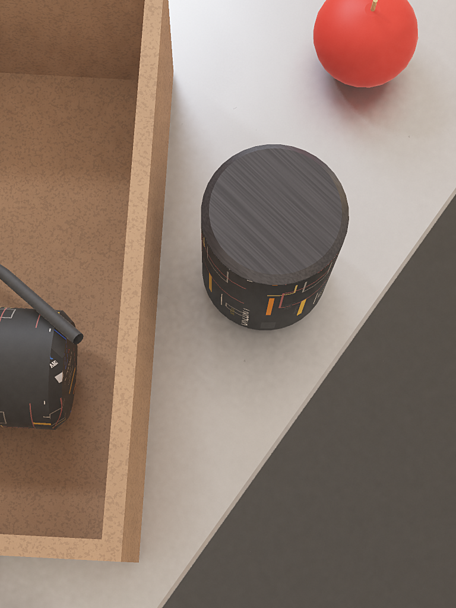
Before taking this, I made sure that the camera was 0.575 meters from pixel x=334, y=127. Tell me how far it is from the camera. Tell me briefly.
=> Using the given value, 0.575 meters.
